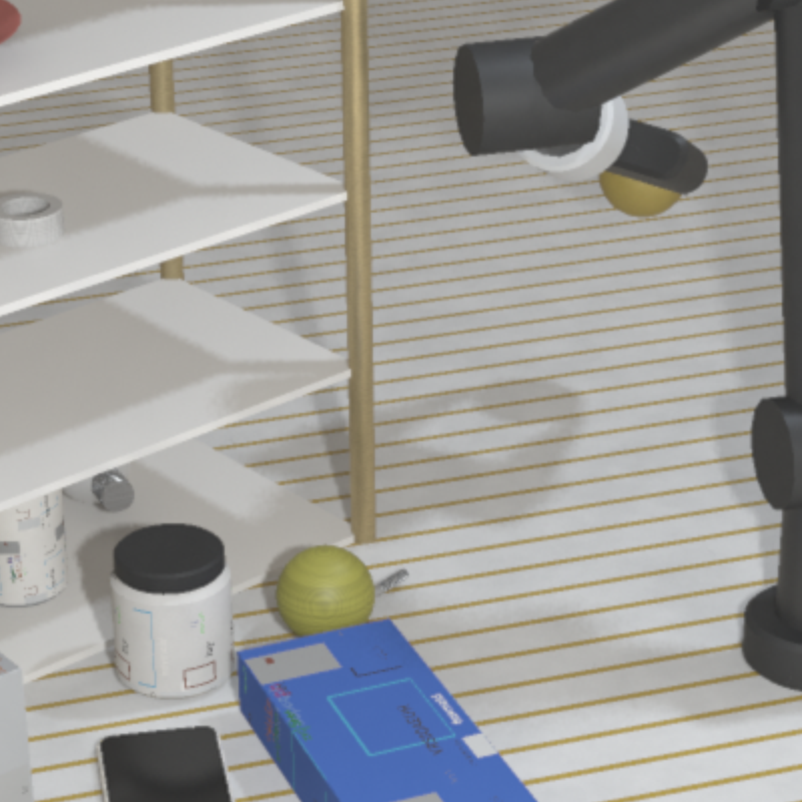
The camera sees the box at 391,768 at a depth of 1.53 m.
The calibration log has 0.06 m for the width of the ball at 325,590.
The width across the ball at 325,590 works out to 0.06 m.
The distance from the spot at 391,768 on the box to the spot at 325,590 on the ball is 0.19 m.
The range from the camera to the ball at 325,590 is 1.6 m.
